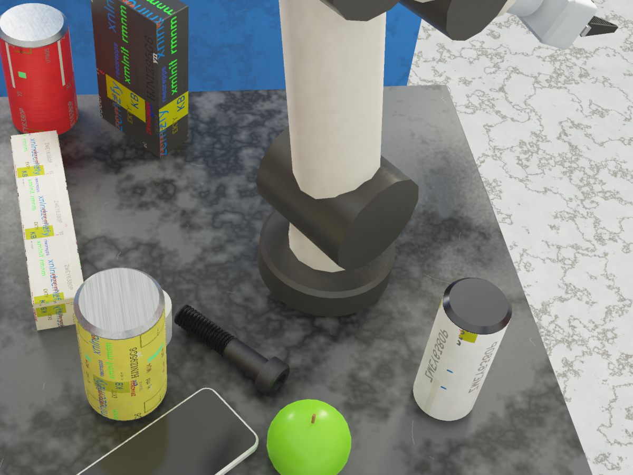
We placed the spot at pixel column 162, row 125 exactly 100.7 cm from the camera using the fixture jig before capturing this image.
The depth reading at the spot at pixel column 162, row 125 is 100.7 cm.
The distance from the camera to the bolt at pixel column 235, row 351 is 85.7 cm.
